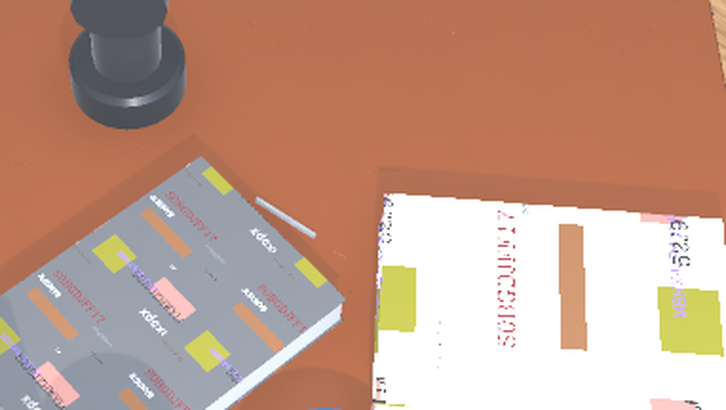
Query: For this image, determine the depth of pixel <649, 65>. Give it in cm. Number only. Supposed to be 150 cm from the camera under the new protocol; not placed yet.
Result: 119.9
